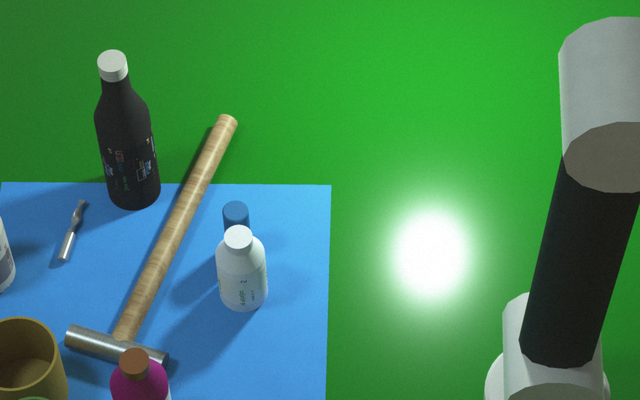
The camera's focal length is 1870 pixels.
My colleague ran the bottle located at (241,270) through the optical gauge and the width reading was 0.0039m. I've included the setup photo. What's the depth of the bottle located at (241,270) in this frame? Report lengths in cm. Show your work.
0.0039m can't be right, so I'll go by the picture.
True size ~ 5.1 cm
Opposite edges: (217, 270), (265, 266)
Size in the image = sqrt((265 - 217)**2 + (270 - 266)**2) = 48 px
Depth = focal length * true size / size in the image = 1870 * 5.1 / 48 = 198.7 cm
